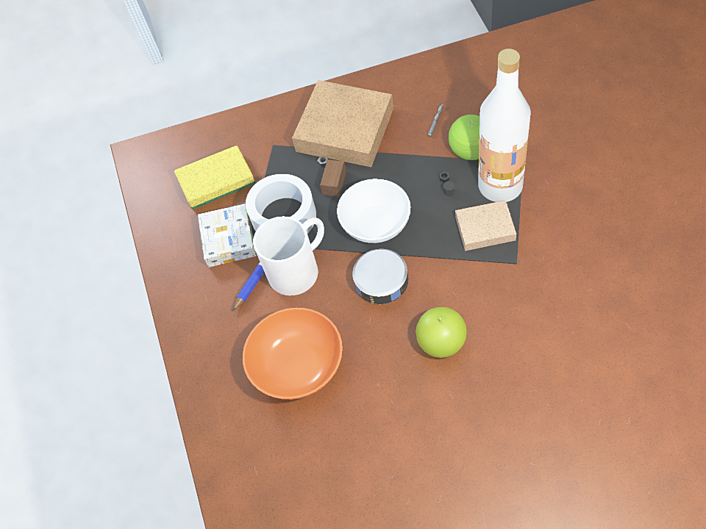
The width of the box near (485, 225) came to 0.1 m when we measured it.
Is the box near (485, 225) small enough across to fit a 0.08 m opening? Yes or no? No.
